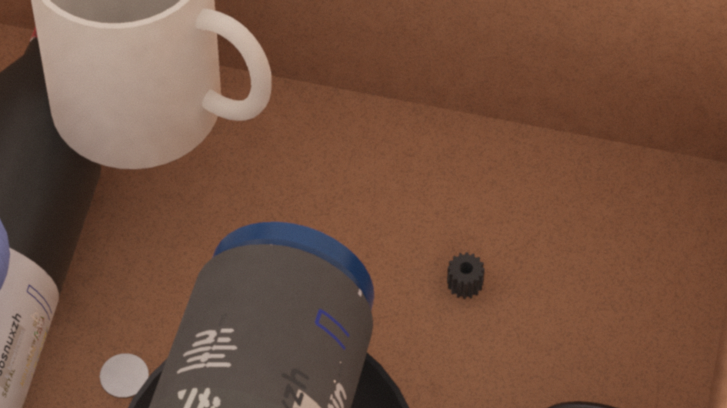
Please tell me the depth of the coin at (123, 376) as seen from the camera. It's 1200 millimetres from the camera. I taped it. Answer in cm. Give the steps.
Depth ≈ 120.0 cm (from the question)
No estimate is needed, so the answer is 120.0 cm.
